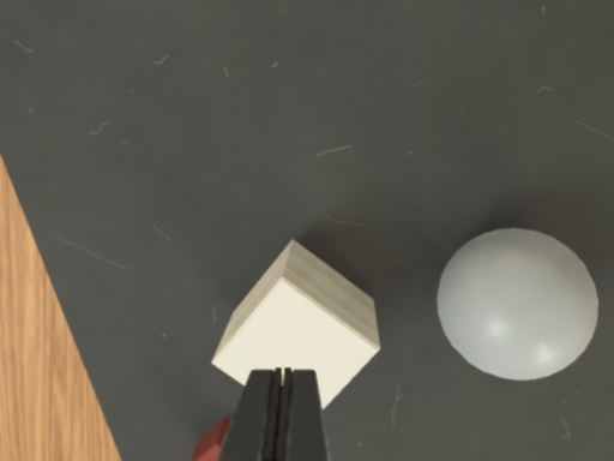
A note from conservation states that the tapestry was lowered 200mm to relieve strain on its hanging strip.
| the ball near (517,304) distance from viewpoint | 207mm |
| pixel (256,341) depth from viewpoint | 231mm |
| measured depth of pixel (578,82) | 241mm |
